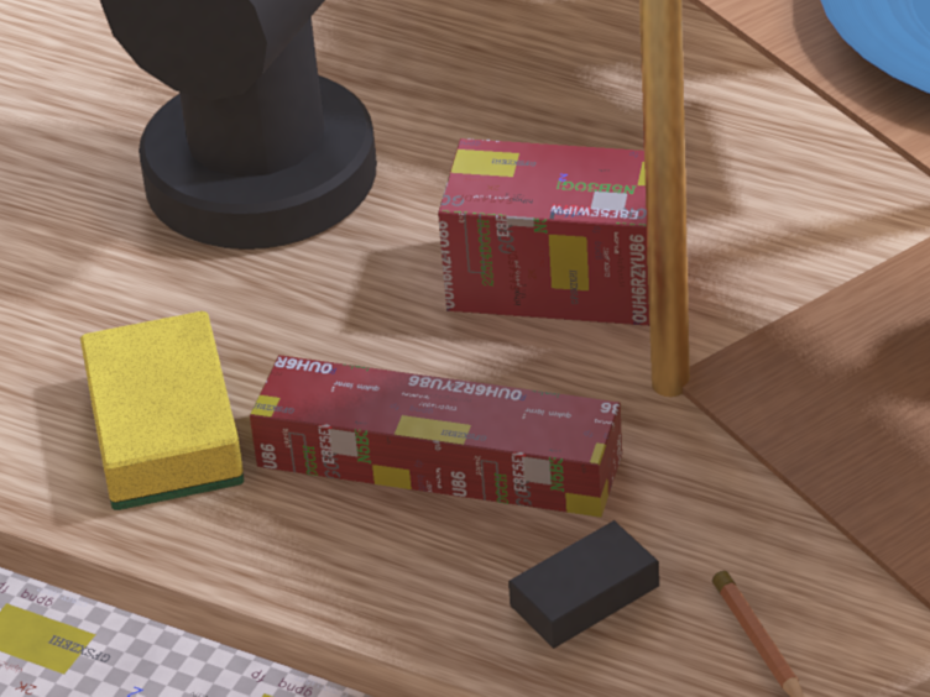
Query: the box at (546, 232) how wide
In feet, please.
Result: 0.4 ft.
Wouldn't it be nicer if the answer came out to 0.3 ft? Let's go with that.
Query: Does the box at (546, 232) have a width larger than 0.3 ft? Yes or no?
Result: Yes.
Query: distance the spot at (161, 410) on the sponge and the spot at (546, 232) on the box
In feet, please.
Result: 0.8 ft.
